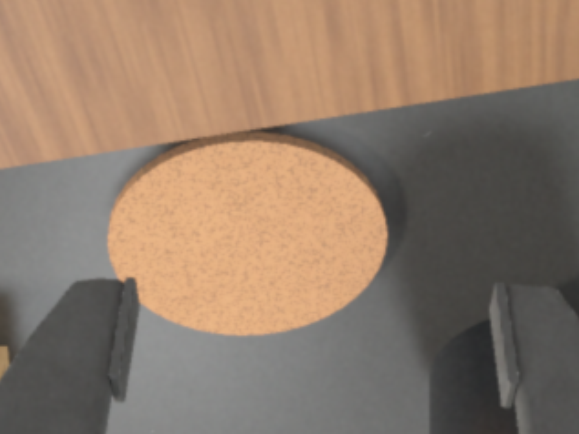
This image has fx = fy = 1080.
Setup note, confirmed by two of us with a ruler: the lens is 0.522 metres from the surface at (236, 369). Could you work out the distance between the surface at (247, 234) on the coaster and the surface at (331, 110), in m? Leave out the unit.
0.071
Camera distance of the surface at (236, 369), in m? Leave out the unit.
0.522
